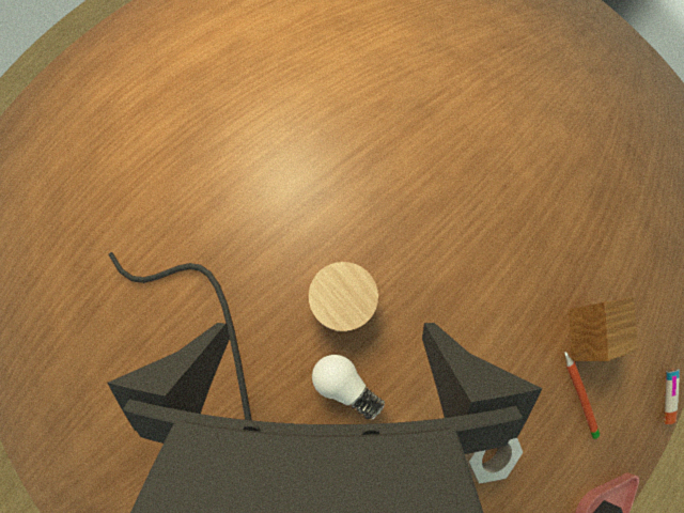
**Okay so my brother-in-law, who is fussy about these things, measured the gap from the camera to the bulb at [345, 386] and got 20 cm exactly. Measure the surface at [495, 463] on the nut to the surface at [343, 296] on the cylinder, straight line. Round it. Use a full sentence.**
A straight line from the surface at [495, 463] on the nut to the surface at [343, 296] on the cylinder would be 20 cm long.

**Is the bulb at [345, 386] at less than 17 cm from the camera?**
no

